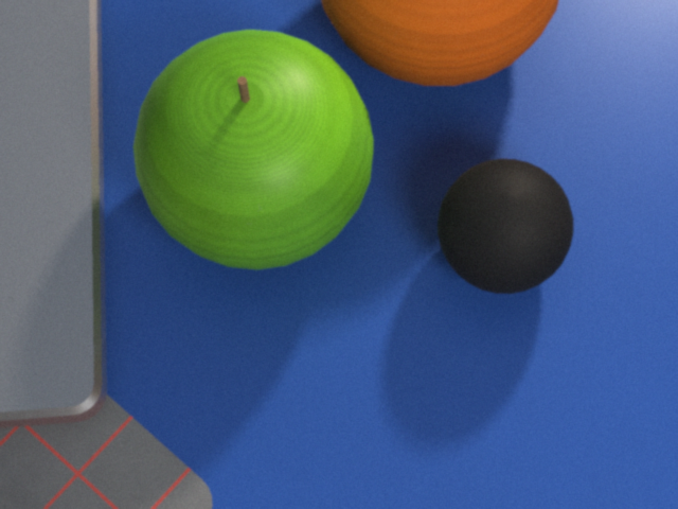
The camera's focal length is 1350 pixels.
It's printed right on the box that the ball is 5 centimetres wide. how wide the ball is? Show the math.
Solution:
Physical size ≈ 5.0 cm (as stated)
No estimate is needed, so the answer is 5.0 cm.
